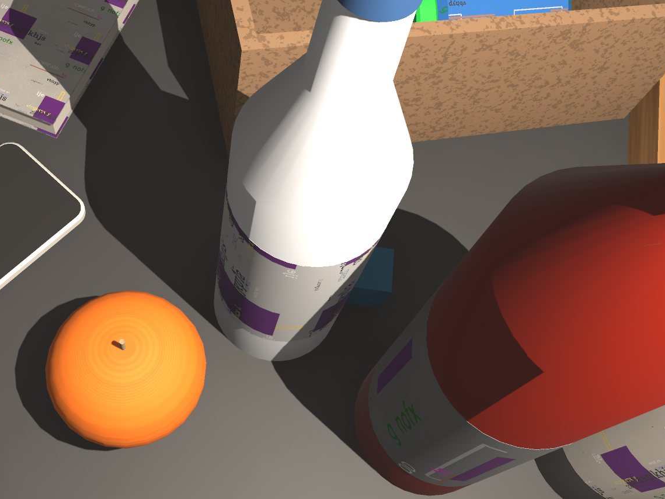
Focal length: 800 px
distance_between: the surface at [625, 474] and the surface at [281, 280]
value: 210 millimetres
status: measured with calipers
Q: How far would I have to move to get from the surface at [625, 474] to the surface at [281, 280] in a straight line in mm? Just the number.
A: 210
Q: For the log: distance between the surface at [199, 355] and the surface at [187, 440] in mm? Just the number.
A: 67
